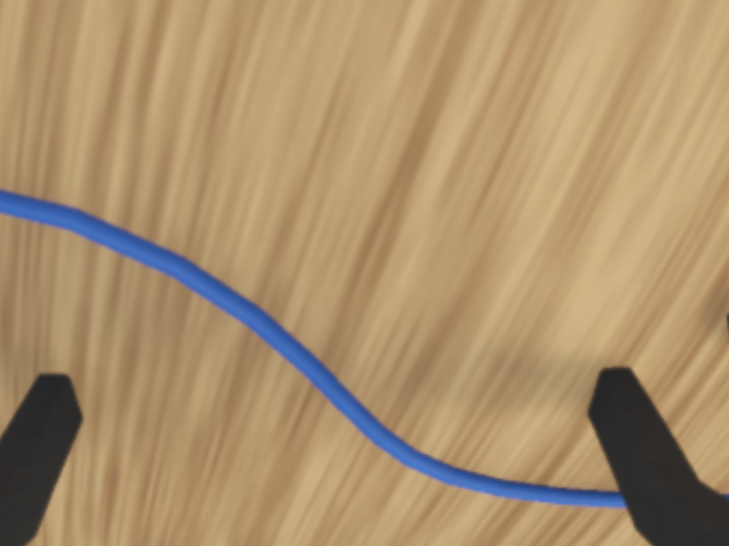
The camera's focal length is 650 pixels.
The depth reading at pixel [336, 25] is 9 centimetres.
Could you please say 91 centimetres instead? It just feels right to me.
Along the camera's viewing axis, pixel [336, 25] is 9 centimetres out.
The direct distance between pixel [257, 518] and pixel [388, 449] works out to 4 centimetres.
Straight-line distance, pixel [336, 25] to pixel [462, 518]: 11 centimetres.
